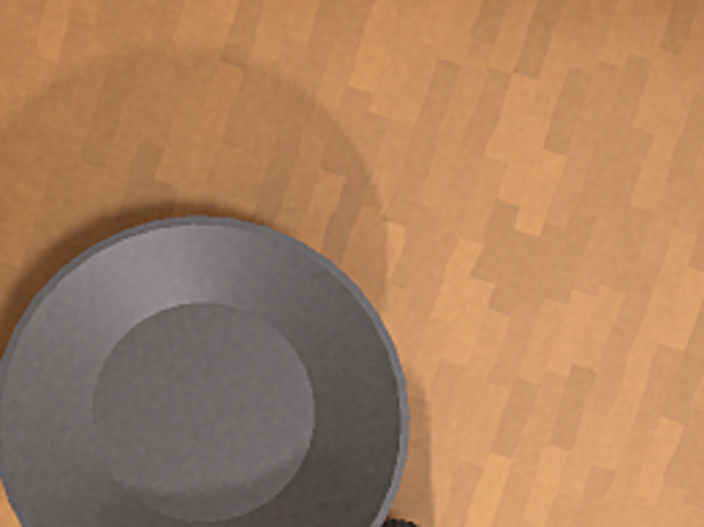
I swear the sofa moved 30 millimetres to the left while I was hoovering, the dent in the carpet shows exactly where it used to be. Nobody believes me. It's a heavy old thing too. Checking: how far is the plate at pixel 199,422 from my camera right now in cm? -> 40.9 cm.
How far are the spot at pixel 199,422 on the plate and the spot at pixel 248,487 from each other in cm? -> 3 cm.
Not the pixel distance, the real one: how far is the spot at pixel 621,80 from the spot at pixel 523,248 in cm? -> 7 cm.
